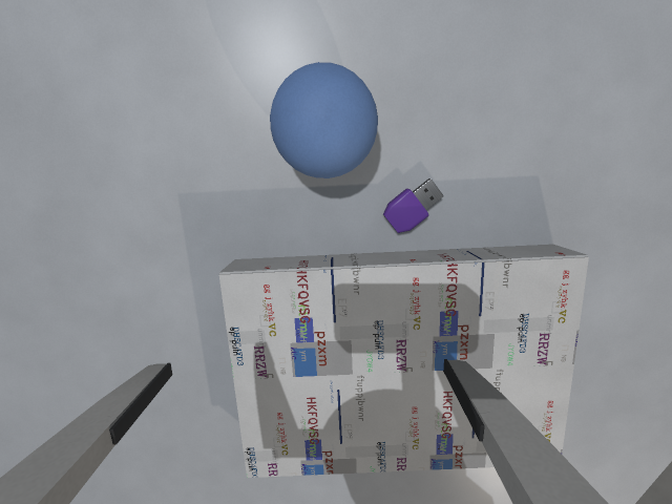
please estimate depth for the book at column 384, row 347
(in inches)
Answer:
6.7 in.
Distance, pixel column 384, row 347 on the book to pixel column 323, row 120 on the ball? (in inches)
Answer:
4.5 in.
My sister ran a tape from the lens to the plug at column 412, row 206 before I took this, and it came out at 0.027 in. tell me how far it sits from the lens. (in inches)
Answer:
It looks closer to 6.7 in, so I'd double-check that 0.027 in.
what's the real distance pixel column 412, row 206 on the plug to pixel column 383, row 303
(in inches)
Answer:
2.1 in.
